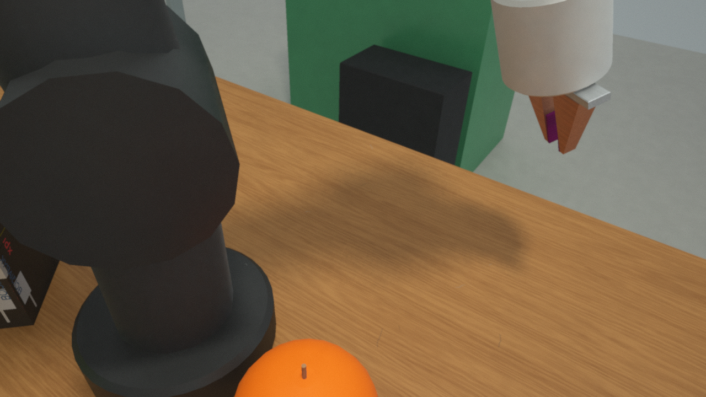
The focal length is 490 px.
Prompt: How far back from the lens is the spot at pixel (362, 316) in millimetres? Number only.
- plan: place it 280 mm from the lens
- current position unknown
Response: 380

